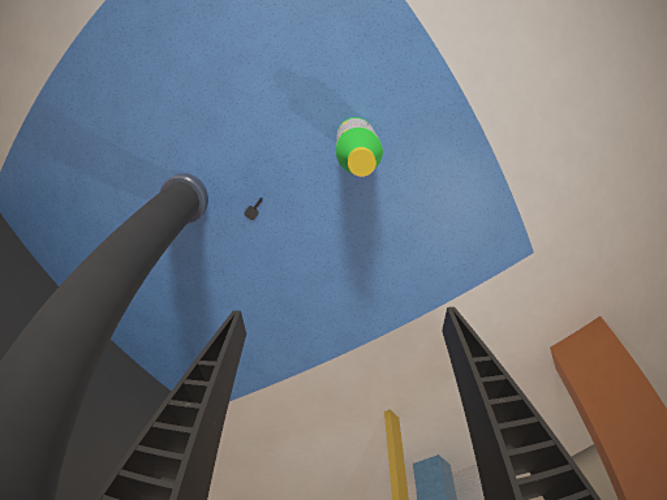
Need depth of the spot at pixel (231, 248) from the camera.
61.7 cm
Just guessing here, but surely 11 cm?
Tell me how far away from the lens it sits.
61.7 cm
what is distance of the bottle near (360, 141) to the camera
37.7 cm
